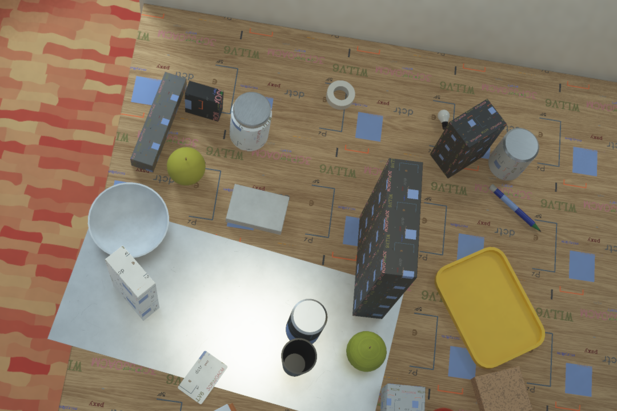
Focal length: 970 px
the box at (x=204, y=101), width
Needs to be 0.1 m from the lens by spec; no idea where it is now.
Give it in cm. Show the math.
Distance from the camera ≈ 188.7 cm
Endpoints: (184, 95), (222, 106)
Size in the image = √((222 - 184)² + (106 - 95)²) = 40 px
Real size = distance from the camera × size in the image / focal length = 188.7 × 40 / 970 = 7.8 cm
